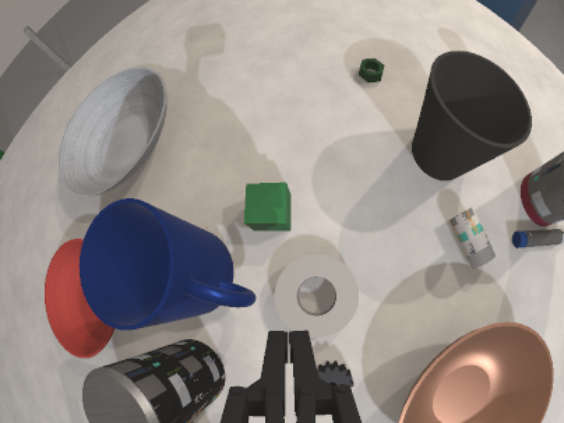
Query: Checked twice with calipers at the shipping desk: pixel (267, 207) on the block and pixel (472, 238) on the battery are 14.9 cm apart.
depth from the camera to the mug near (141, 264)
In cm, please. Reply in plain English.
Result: The depth is 19.1 cm.
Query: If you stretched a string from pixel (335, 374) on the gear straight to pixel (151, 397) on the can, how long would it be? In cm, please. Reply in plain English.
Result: It comes to 11.8 cm.
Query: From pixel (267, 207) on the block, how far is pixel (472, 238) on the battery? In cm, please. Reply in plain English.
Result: That's given as 14.9 cm.
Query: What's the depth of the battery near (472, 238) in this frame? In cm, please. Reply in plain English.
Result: It's 16.6 cm away.
